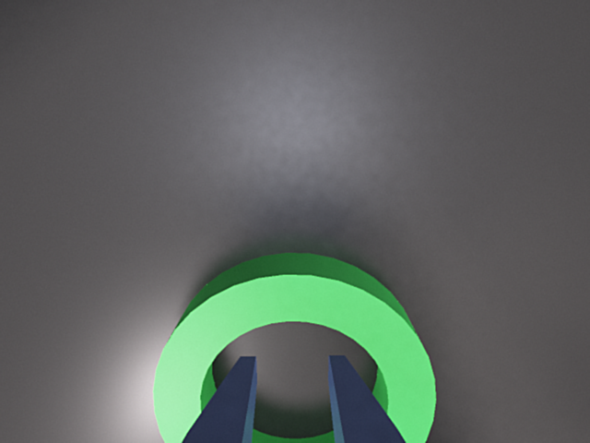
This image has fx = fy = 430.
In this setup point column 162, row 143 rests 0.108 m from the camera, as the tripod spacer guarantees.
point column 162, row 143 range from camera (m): 0.108
